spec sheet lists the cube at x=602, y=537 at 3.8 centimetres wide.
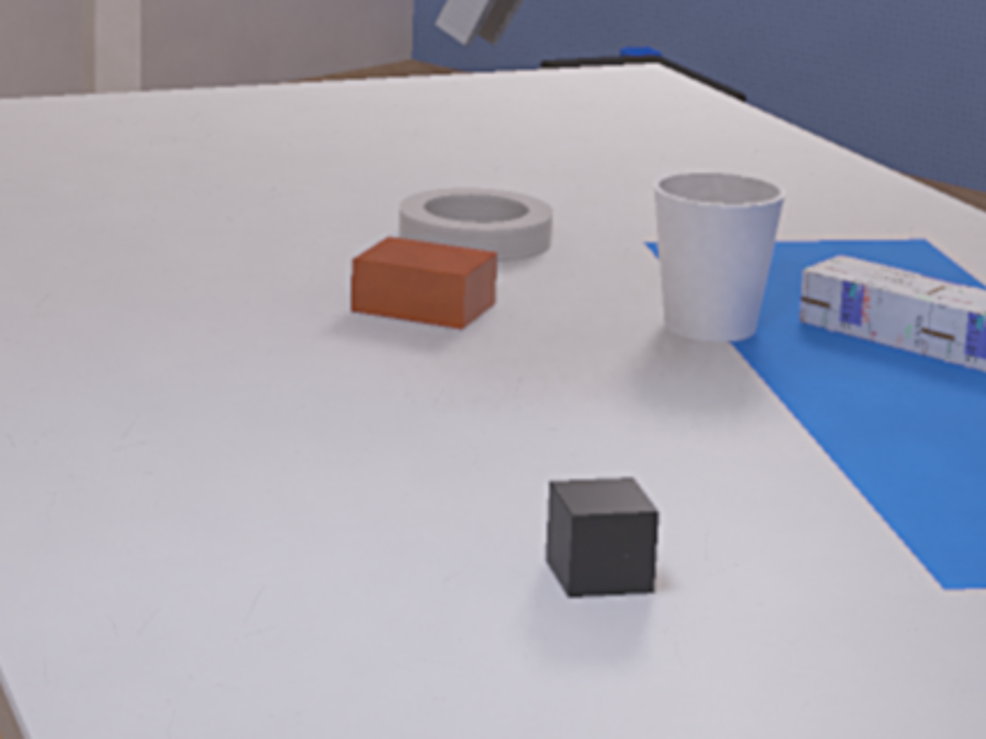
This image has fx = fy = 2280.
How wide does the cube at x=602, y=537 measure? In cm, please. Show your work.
True size ~ 3.8 cm, as given
There's nothing to calculate: the width is 3.8 cm.
